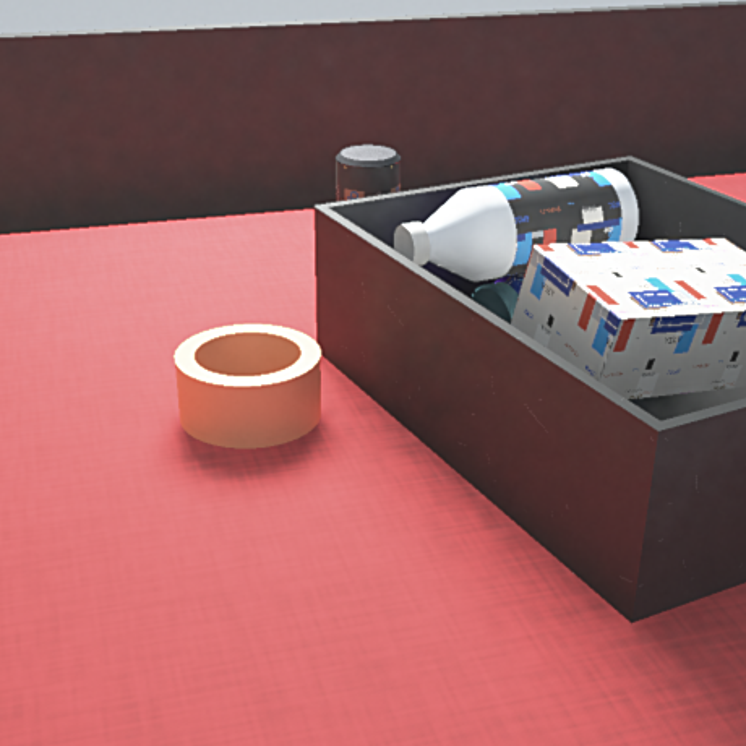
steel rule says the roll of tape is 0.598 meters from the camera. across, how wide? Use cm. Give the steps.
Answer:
Distance = 59.8 cm (your figure)
Endpoints: (177, 385), (320, 385)
Span in the image = 320 - 177 = 143 px
Focal length ≈ 1200 px
Actual span = distance * span in the image / focal length = 59.8 * 143 / 1200 = 7.1 cm
